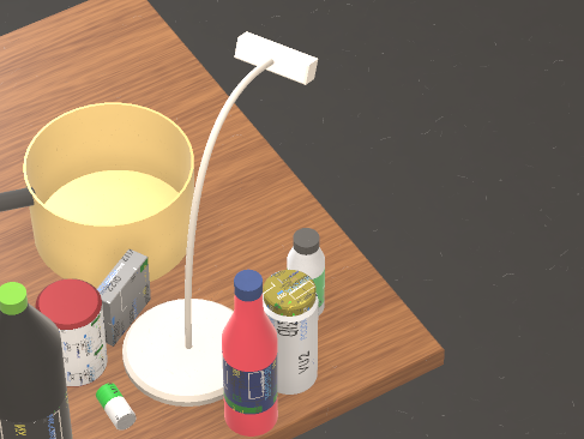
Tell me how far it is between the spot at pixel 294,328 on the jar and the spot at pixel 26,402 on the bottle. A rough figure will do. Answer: 0.3 m
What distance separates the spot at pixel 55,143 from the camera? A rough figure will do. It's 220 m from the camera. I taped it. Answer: About 2.8 m, going by the photo. Is 220 m a typo?
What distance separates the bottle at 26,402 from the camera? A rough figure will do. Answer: 2.4 m
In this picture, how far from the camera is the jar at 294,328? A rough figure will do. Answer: 2.5 m
